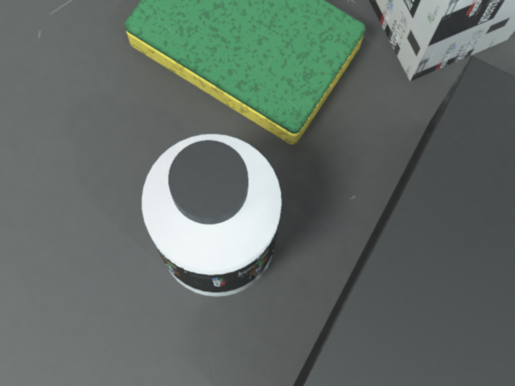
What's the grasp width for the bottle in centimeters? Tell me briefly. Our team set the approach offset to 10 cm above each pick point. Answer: 5.6 centimetres, roughly.
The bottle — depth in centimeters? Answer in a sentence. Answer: It's 36.4 centimetres away.
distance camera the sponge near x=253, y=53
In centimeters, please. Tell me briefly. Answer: 48.6 centimetres.
